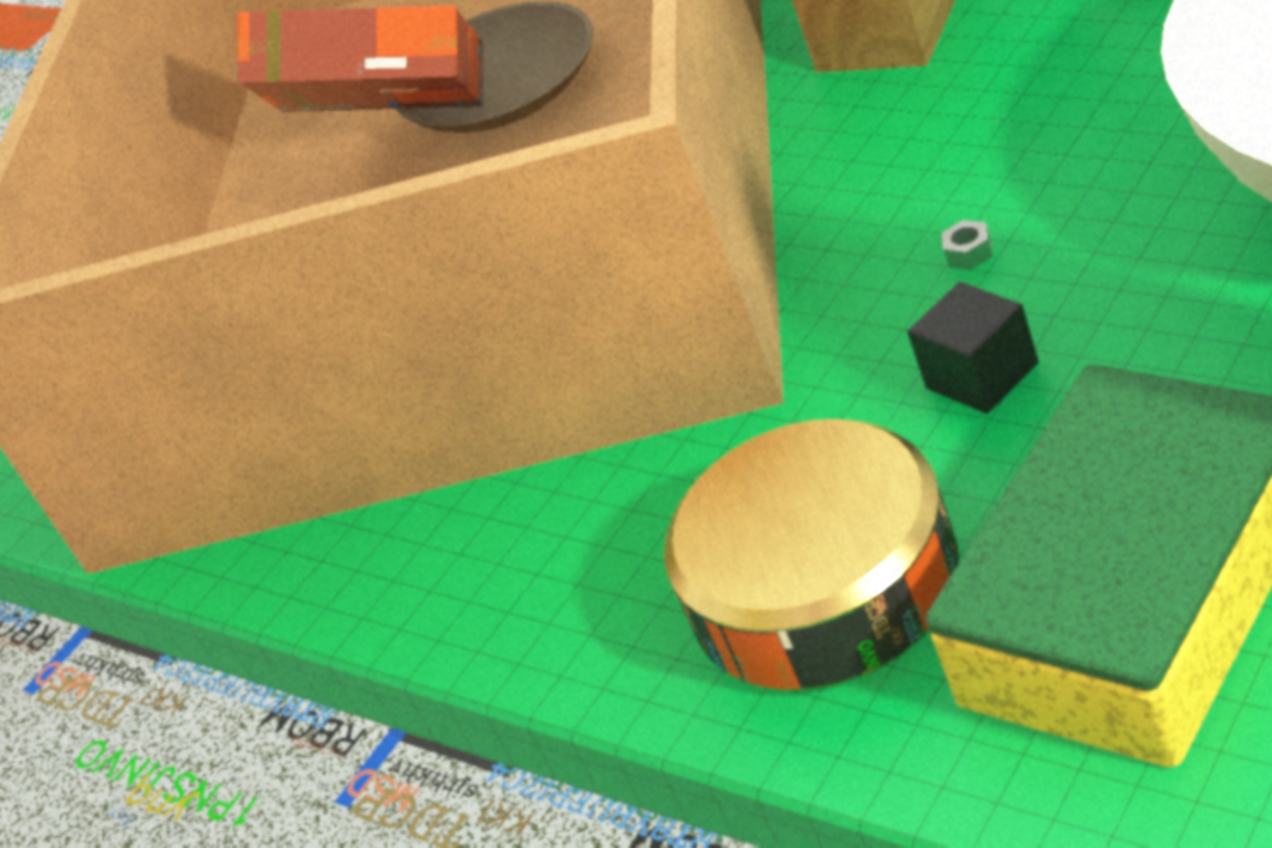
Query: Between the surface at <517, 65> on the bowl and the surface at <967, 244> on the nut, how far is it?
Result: 27.9 centimeters.
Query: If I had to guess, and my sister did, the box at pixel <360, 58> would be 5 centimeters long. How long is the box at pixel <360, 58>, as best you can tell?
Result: 10 centimeters.
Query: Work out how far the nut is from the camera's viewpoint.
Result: 76.1 centimeters.
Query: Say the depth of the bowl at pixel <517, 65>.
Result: 95.7 centimeters.
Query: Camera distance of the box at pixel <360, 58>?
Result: 86.2 centimeters.
